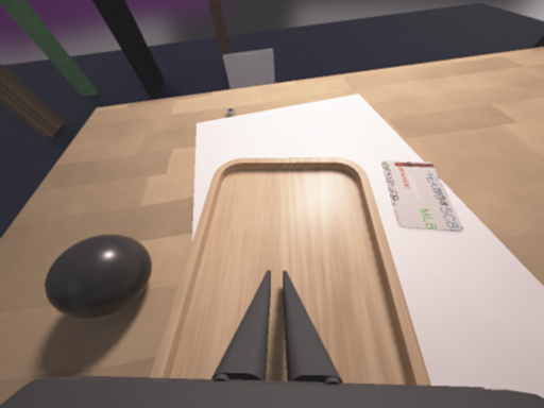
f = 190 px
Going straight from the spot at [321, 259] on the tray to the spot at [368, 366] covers 7 centimeters.
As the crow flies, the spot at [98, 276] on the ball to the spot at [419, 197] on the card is 26.8 centimeters.
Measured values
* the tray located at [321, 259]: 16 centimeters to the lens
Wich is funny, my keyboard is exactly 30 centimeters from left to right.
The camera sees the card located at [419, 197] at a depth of 19.1 centimeters.
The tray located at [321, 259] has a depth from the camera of 16 centimeters.
